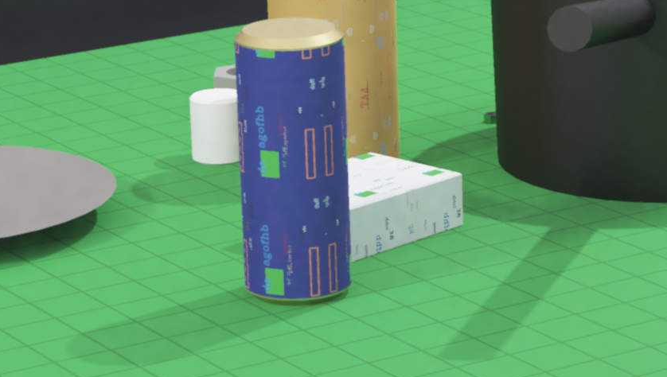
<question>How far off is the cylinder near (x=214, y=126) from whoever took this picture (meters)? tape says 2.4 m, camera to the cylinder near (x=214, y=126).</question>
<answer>2.4</answer>
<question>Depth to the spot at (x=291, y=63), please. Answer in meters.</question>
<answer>2.01</answer>
